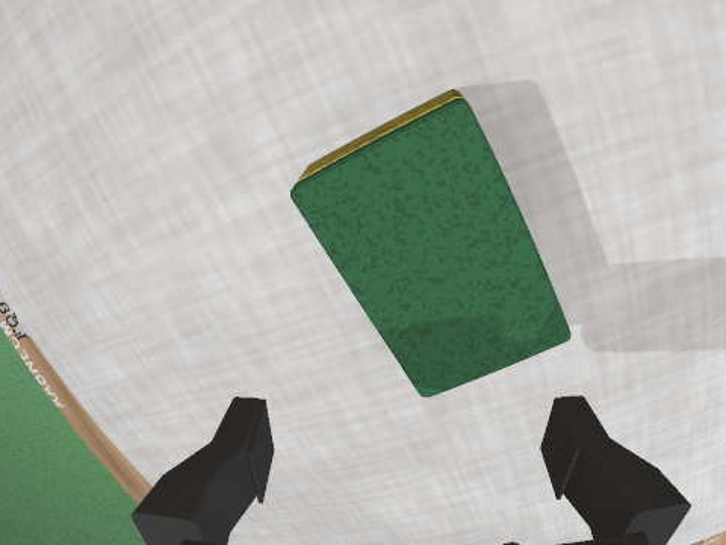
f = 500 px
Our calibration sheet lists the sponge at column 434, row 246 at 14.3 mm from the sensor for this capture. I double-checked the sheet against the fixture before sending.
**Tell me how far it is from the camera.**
That 14.3 mm doesn't fit this picture. I'd estimate 14.3cm.

